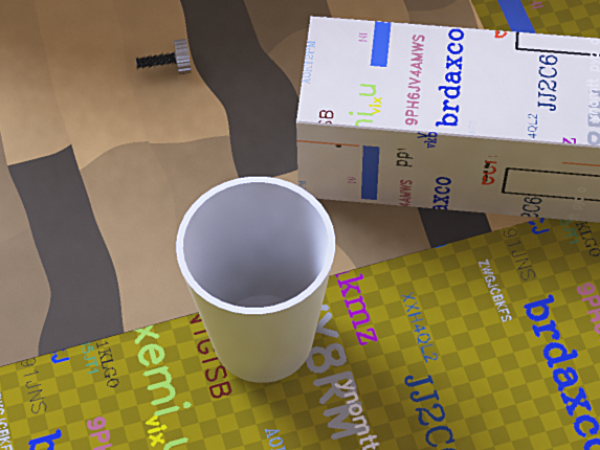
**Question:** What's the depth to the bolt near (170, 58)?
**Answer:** roughly 33.7in

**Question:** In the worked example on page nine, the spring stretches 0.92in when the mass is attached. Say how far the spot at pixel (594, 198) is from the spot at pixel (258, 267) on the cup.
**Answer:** roughly 6.9in

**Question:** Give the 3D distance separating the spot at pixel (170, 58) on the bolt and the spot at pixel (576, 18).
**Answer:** roughly 9.1in

